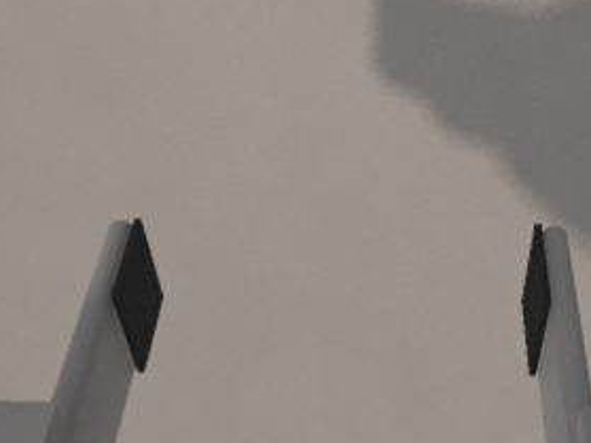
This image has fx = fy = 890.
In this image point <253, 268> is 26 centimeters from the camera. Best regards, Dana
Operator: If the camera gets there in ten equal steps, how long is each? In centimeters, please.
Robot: 2.6 centimeters
